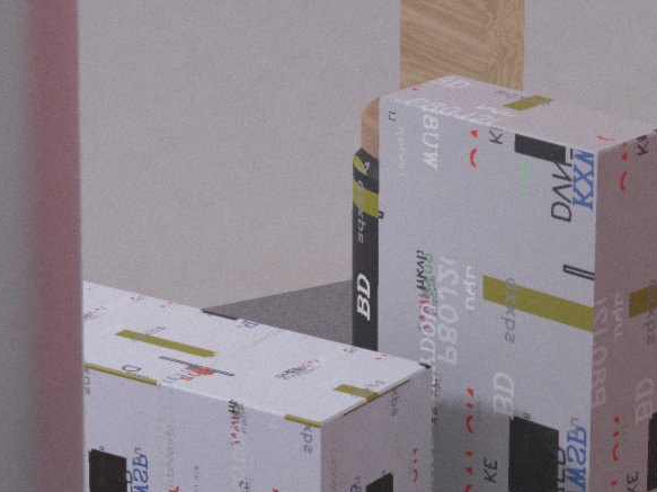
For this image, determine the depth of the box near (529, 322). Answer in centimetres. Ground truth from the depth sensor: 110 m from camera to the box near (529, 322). That 110 m doesn't fit this picture. I'd estimate 112 centimetres.
